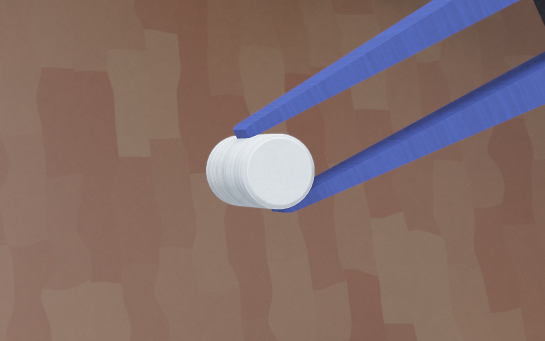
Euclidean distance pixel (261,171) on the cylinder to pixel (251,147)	0.7 centimeters
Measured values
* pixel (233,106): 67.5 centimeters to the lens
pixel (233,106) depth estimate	67.5 centimeters
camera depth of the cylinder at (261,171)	46 centimeters
